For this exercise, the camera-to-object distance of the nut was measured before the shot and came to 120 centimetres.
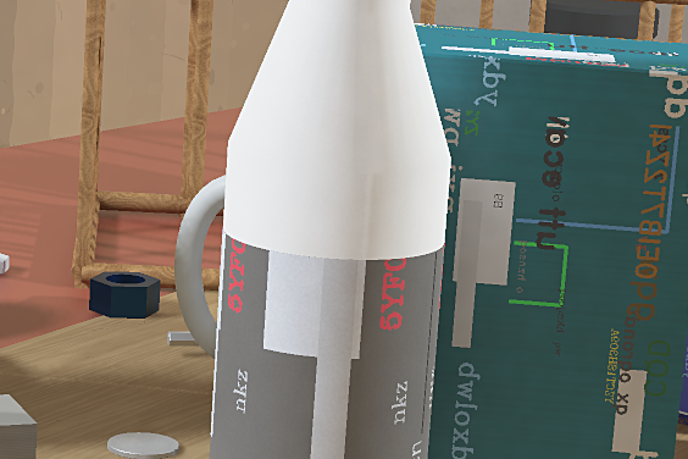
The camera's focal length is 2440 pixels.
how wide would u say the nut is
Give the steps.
Distance from the camera ≈ 120.0 cm (as stated)
Edge pixels: (89, 293), (159, 296)
Span in the image = sqrt((159 - 89)^2 + (296 - 293)^2) = 70 px
Real span = distance from the camera * span in the image / focal length = 120.0 * 70 / 2440 = 3.4 cm
